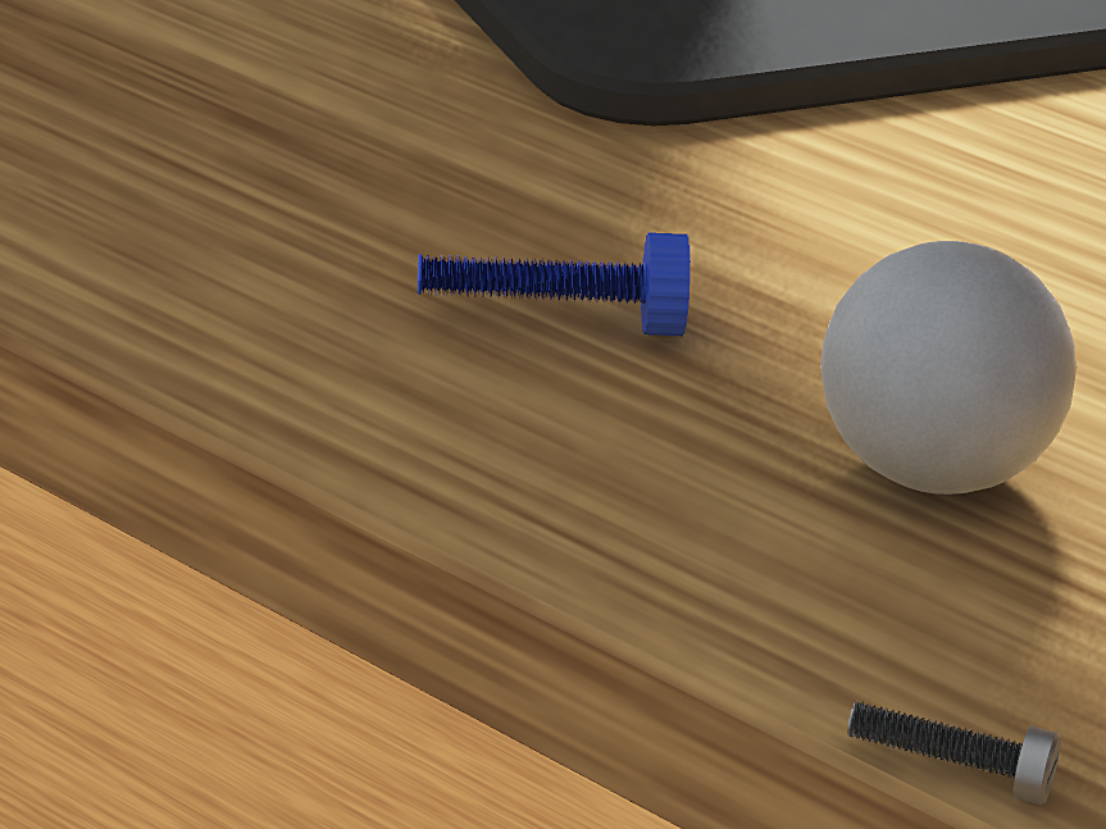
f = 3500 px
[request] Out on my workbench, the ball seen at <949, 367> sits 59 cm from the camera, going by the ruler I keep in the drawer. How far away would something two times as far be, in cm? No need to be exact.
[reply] 118 cm.
